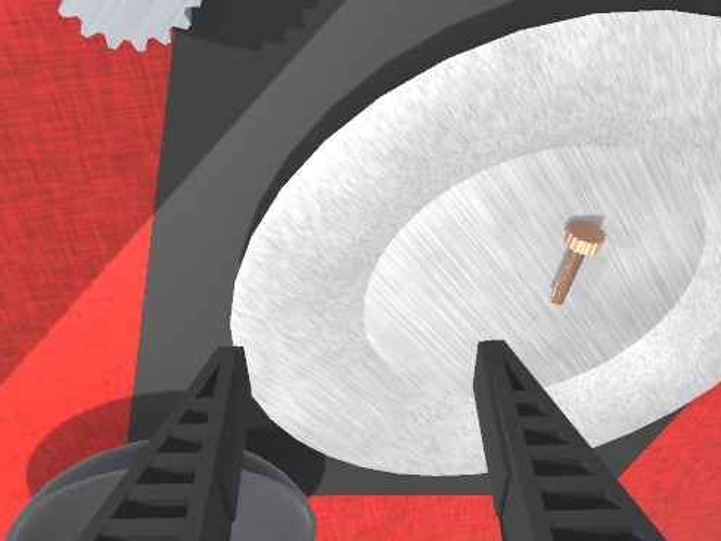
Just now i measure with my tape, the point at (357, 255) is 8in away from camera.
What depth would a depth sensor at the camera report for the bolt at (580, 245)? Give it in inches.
8in
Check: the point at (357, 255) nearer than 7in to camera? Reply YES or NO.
NO
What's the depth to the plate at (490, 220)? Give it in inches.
8in
